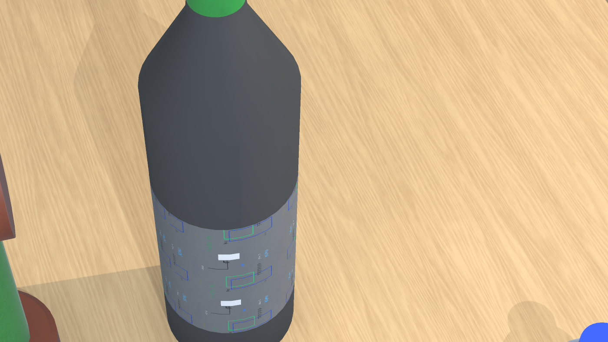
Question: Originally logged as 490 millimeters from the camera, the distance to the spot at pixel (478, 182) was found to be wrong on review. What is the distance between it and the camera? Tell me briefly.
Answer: The camera is separated from the spot at pixel (478, 182) by 900 millimeters.

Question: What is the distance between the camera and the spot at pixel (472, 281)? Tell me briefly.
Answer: Seen from the camera, the spot at pixel (472, 281) lies at a depth of 845 millimeters.

